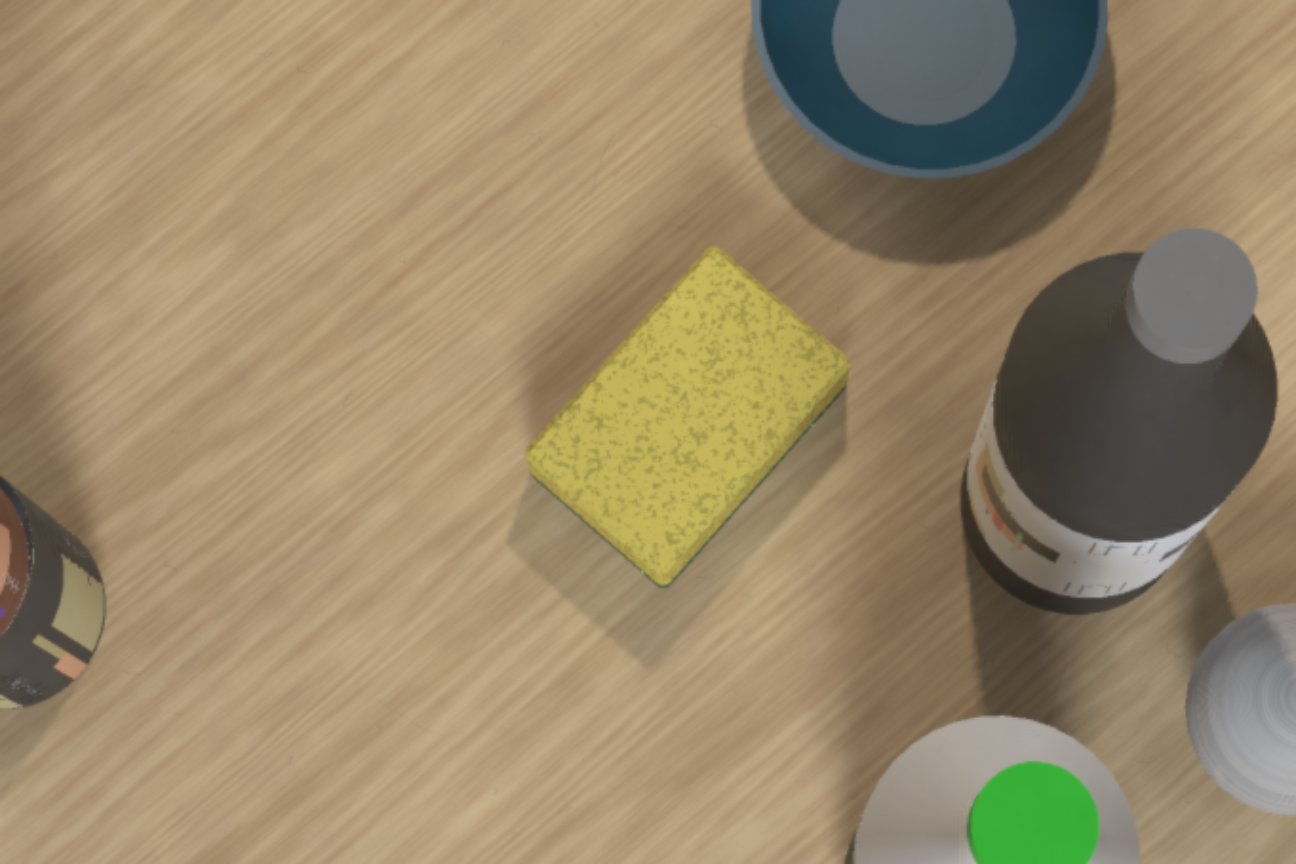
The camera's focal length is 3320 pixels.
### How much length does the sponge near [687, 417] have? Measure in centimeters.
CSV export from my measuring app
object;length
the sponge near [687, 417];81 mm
8.1 cm

